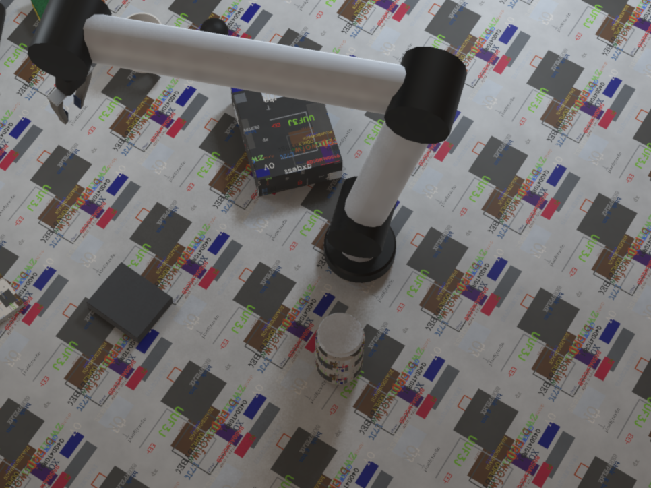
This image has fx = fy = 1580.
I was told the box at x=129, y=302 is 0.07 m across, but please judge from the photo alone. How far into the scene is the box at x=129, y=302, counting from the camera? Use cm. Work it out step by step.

Real size: about 12.1 cm
Opposite edges: (103, 283), (156, 321)
Apparent size = sqrt((156 - 103)^2 + (321 - 283)^2) = 65 px
Distance from the camera = focal length * real size / apparent size = 1580 * 12.1 / 65 = 294.1 cm
